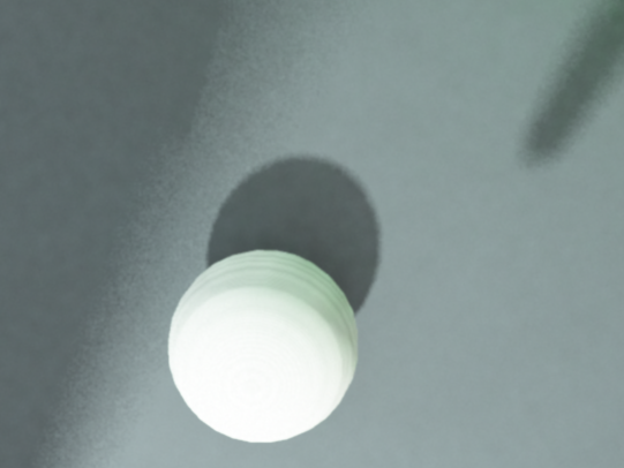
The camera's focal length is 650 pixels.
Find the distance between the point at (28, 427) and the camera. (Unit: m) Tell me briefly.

It's roughly 0.18 meters from the lens.

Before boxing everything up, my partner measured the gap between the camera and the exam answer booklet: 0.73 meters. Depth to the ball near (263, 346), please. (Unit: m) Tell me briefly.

I'd estimate 0.13 meters.

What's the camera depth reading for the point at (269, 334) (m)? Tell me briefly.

The depth is 0.13 meters.

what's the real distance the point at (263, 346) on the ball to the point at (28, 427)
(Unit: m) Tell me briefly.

I get 0.09 meters.

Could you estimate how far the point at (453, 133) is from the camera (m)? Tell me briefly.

About 0.16 meters.

